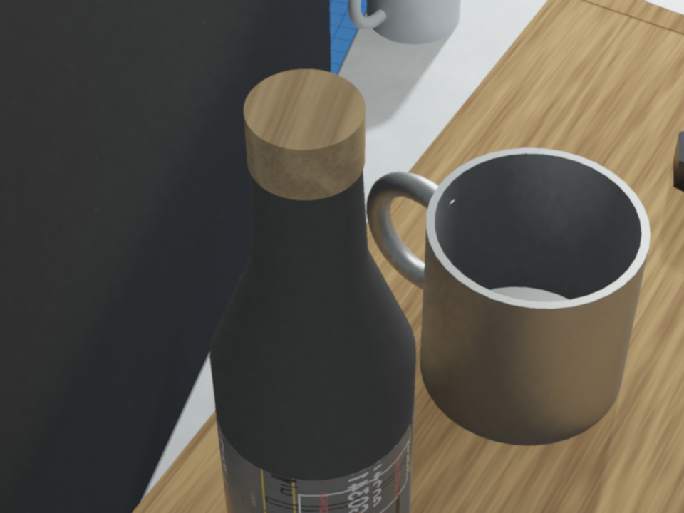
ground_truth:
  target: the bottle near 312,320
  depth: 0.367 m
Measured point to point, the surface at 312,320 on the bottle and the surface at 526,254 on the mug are 0.21 m apart.
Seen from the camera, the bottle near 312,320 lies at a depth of 0.367 m.
